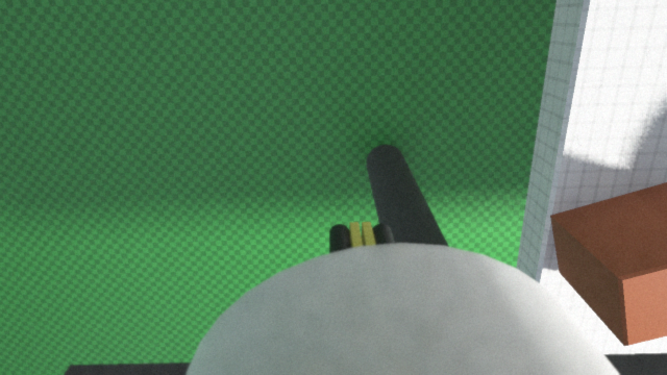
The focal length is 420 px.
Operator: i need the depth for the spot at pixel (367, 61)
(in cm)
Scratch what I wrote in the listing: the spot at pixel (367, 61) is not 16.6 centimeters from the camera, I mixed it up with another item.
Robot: 91.1 centimeters
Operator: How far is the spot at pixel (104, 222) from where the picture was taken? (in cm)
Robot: 105.5 centimeters
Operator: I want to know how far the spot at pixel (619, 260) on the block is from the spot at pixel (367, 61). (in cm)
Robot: 78.6 centimeters
